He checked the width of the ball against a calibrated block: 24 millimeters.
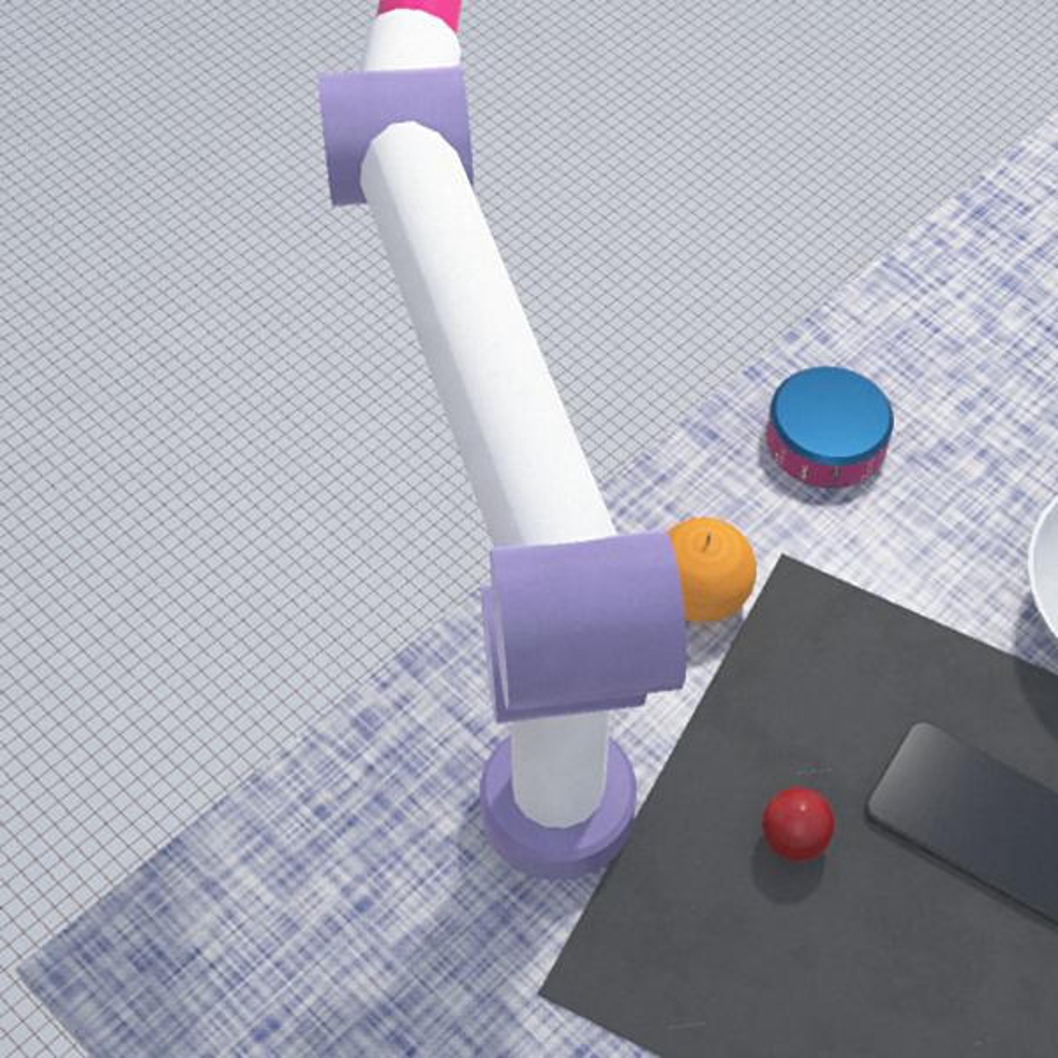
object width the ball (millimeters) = 24
